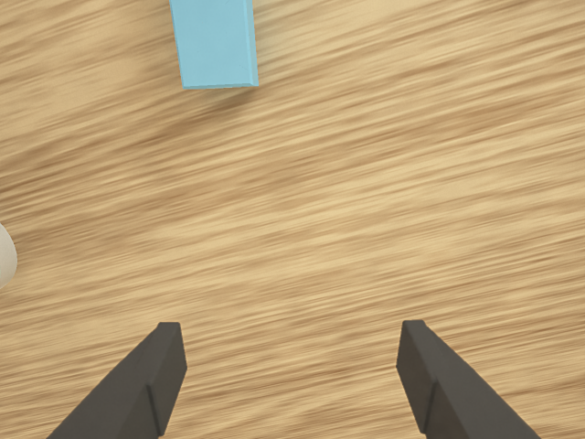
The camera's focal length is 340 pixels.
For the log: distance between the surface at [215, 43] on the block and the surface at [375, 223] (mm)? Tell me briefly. About 170mm, straight-line.
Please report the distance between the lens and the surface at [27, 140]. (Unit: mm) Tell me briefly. 248mm or so.
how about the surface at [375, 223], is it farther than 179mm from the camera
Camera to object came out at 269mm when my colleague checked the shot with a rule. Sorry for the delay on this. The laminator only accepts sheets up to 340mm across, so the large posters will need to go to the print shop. yep
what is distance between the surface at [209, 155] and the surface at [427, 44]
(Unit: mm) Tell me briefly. Straight line: 168mm.
